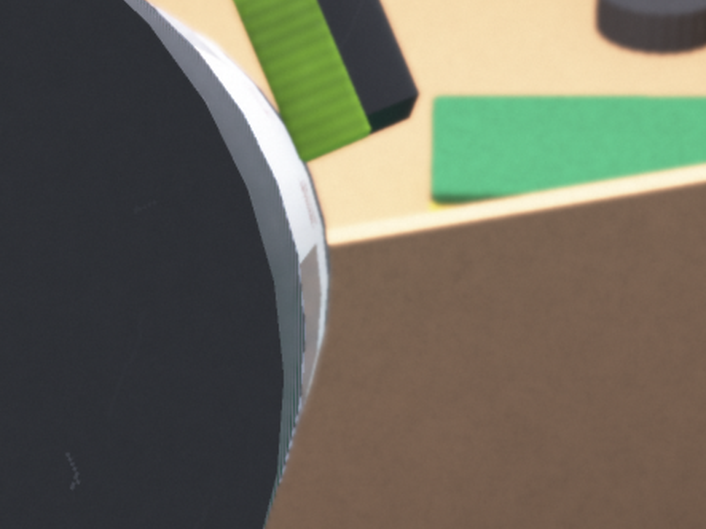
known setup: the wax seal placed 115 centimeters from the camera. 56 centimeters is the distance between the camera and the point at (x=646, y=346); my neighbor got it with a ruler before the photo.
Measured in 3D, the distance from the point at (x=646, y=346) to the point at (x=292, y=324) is 42 centimeters.
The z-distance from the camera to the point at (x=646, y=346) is 56 centimeters.
